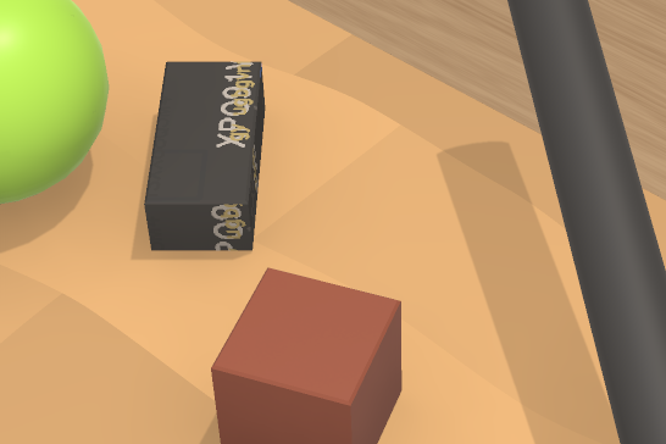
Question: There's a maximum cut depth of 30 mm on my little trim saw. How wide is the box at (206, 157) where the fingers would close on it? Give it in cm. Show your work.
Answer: Depth ≈ 51.1 cm
Opposite edges: (152, 151), (260, 161)
Size in the image = sqrt((260 - 152)^2 + (161 - 151)^2) = 108 px
Focal length ≈ 1730 px
Physical size = depth * size in the image / focal length = 51.1 * 108 / 1730 = 3.2 cm
